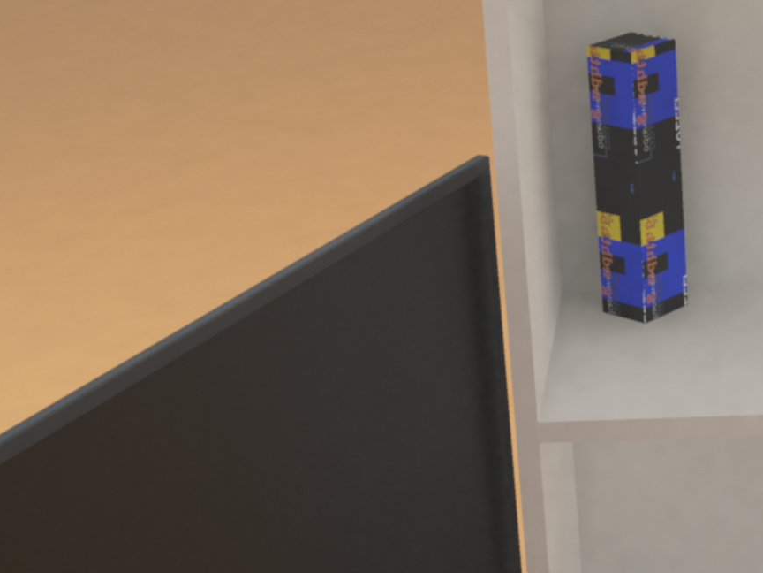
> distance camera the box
about 1.48 m
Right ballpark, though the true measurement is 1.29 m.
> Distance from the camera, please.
1.29 m
